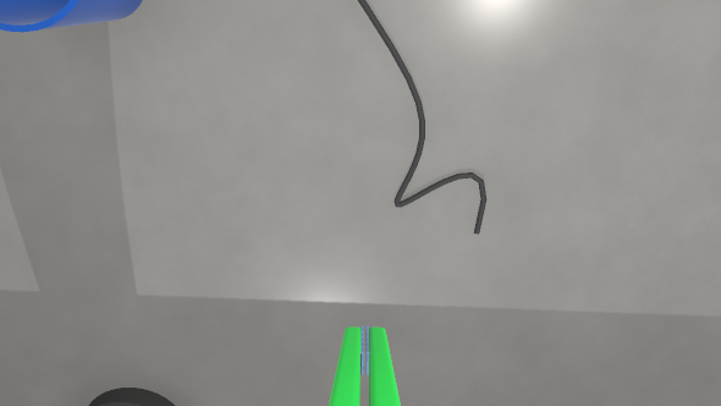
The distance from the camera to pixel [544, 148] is 12.5in.
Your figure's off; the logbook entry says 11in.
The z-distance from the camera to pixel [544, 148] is 11in.
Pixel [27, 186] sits 11in from the camera.
